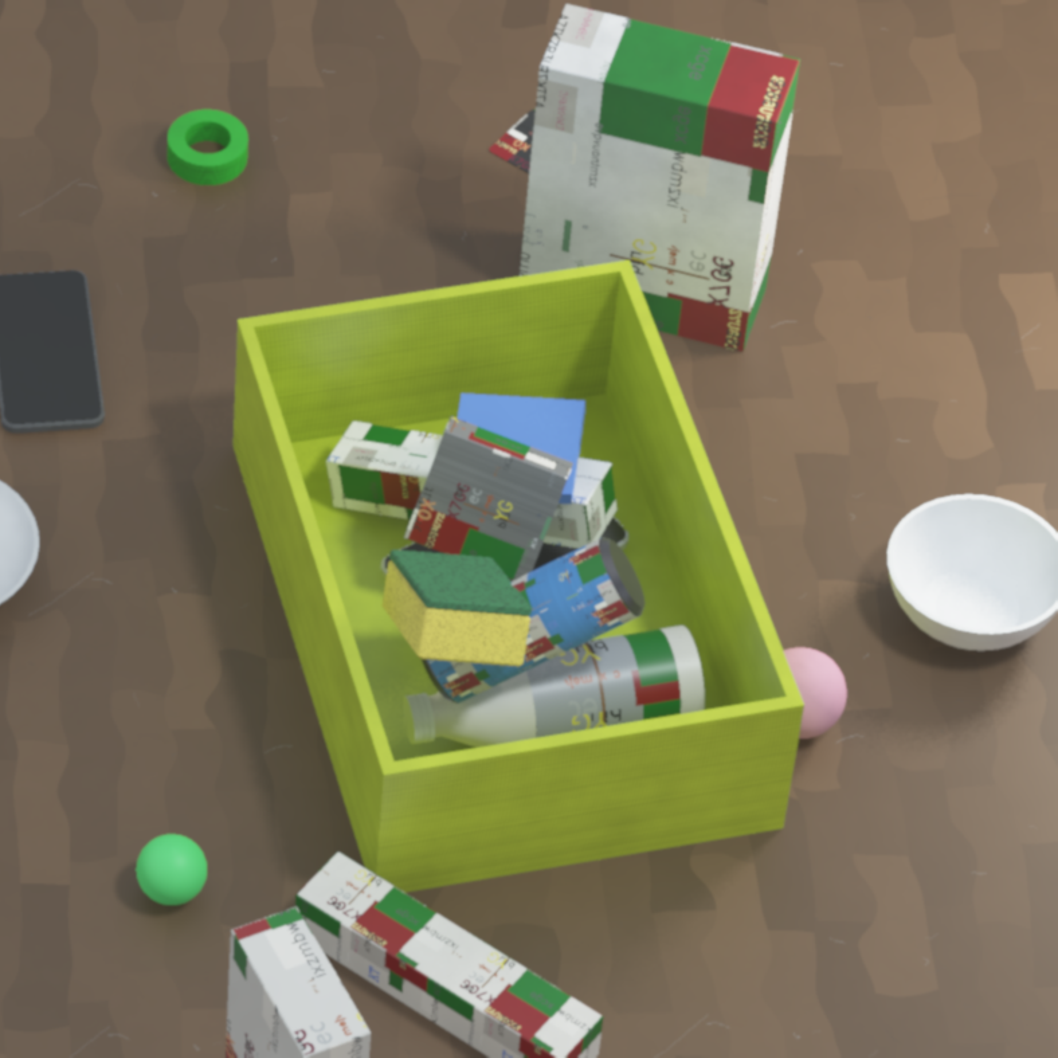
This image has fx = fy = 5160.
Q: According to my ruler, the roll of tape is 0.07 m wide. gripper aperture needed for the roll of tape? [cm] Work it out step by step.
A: Actual span = 7.0 cm (from the question)
No estimate is needed, so the answer is 7.0 cm.
